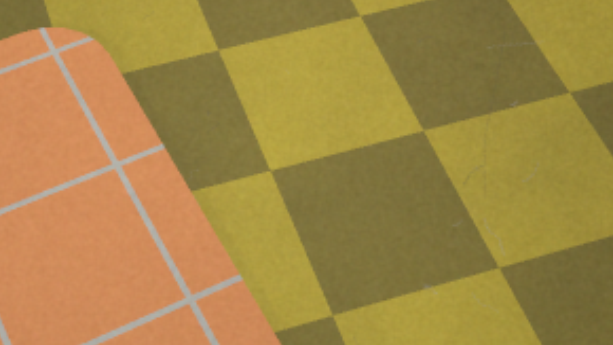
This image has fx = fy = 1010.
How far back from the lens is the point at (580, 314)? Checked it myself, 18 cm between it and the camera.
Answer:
18 cm.
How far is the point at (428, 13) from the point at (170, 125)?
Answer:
6.1 cm.
